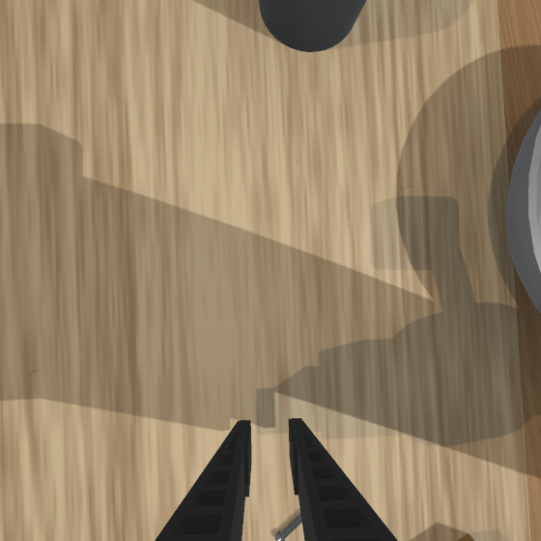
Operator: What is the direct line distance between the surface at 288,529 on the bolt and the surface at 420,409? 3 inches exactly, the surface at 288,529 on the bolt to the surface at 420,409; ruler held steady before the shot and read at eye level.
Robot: 3 inches
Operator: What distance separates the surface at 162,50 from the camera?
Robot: Approx. 5 inches
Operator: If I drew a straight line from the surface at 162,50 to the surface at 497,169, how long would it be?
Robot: Approx. 6 inches
